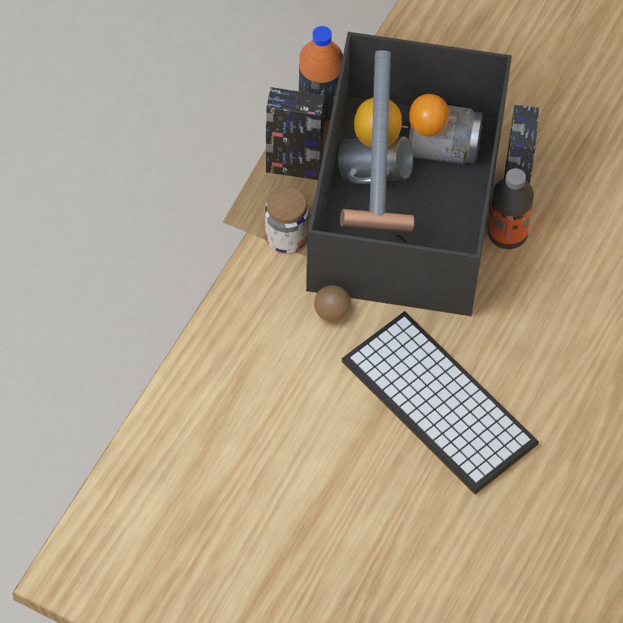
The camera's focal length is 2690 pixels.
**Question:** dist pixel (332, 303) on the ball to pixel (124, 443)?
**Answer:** ~0.38 metres

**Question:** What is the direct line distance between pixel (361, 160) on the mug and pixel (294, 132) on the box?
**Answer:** ~0.12 metres

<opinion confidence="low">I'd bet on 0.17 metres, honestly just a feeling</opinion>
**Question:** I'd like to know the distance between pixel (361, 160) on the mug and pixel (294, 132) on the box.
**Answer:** ~0.12 metres

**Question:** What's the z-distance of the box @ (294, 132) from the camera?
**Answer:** ~4.19 metres

